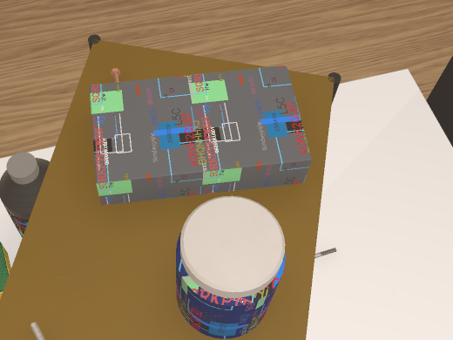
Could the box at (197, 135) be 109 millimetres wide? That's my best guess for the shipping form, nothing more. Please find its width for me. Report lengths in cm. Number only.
10.3
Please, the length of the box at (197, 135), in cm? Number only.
17.1
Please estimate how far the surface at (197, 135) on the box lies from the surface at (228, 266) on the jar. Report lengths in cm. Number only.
15.4
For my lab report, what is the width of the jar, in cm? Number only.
6.8
